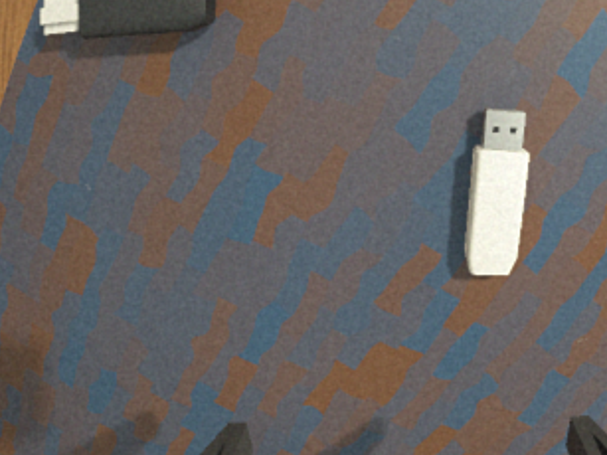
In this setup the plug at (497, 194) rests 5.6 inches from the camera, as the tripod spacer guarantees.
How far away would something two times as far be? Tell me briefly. That comes to 11.2 inches.
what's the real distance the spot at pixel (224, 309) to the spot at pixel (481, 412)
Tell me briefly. Straight line: 3.6 inches.
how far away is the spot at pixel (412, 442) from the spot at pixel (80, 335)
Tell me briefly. It comes to 4.8 inches.
